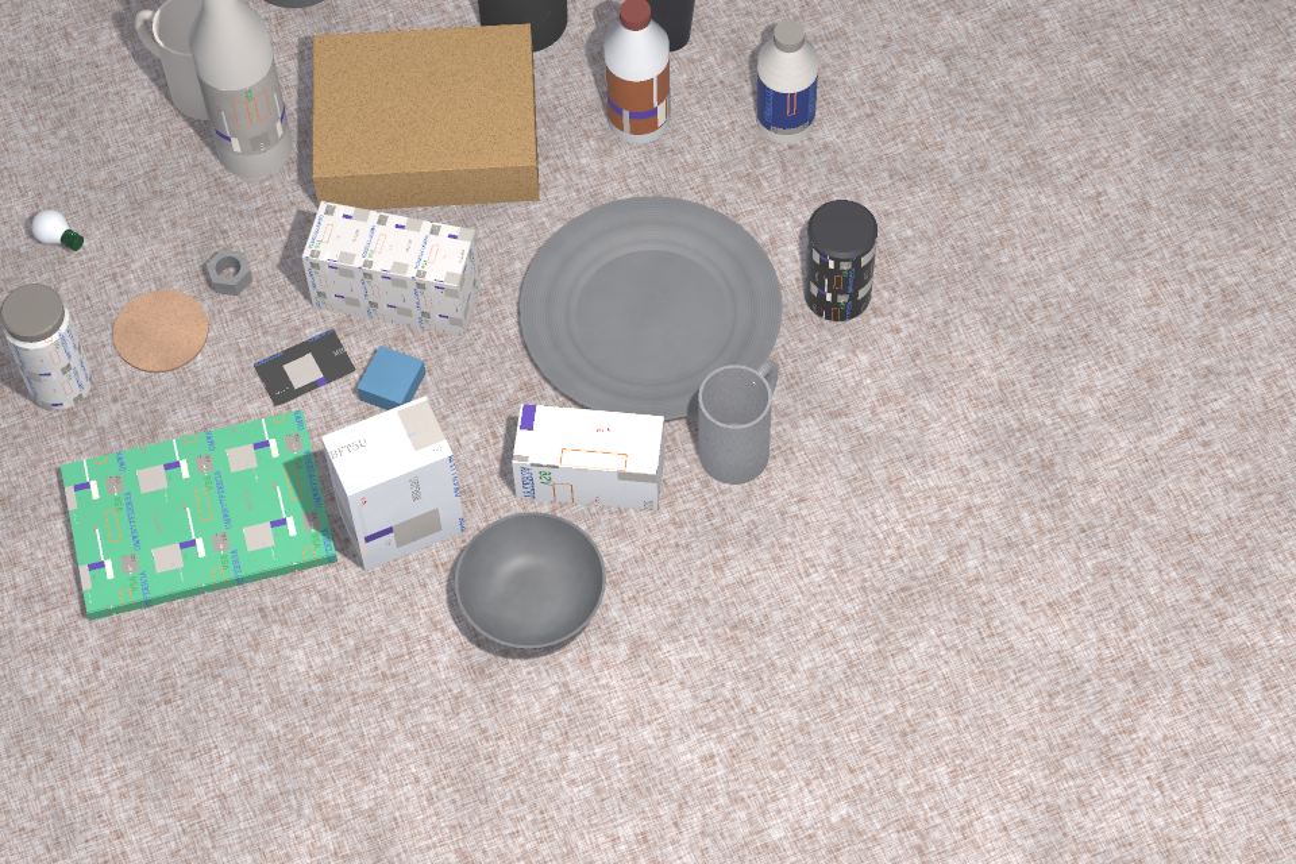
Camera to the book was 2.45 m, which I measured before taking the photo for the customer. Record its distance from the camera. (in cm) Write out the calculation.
Distance = 245.0 cm (your figure)
So the depth is 245.0 cm.
